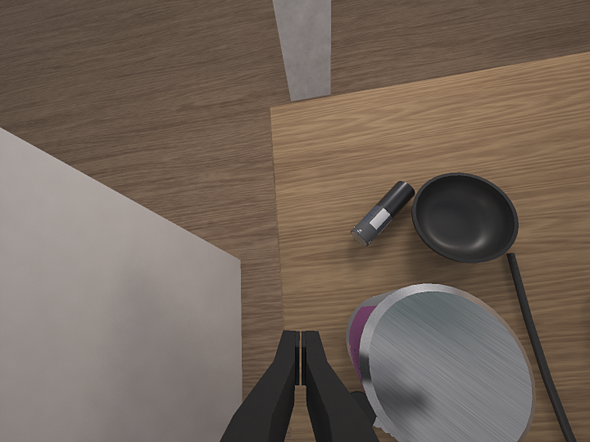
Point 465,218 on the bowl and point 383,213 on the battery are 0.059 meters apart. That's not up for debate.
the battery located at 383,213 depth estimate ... 0.169 meters
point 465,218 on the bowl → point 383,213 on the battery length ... 0.059 meters
